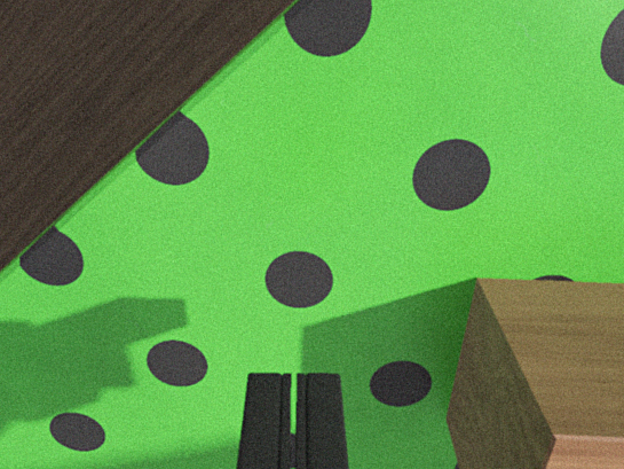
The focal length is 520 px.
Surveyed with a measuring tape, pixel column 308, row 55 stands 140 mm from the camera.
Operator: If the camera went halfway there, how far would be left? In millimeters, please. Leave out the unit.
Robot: 70
